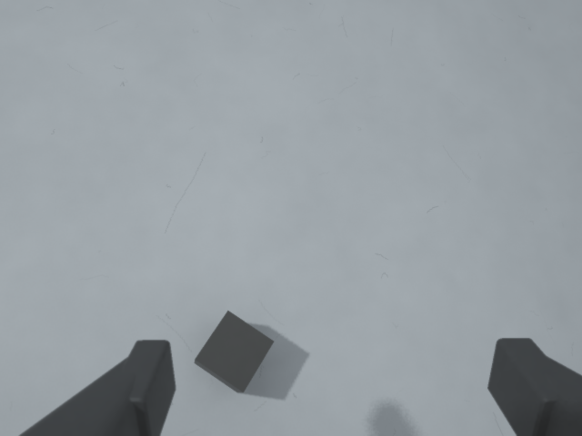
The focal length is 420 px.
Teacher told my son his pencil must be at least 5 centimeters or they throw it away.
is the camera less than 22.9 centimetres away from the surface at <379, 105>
No.
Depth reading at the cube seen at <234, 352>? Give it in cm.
It's about 19.3 centimetres away.
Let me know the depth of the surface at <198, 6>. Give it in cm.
That's 30.4 centimetres.
